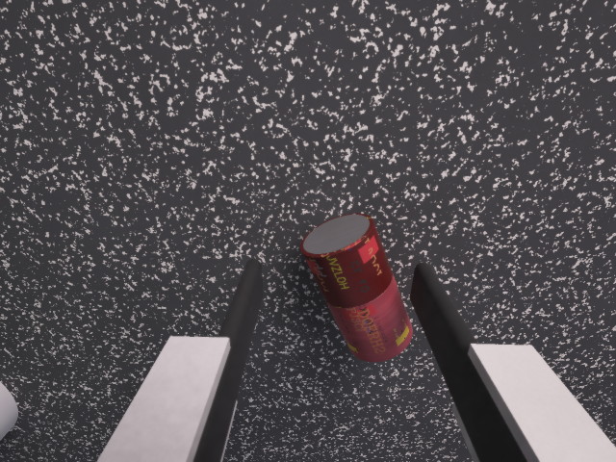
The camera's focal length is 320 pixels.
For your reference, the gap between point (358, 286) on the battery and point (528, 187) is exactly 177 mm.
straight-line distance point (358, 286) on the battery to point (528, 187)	177 mm.
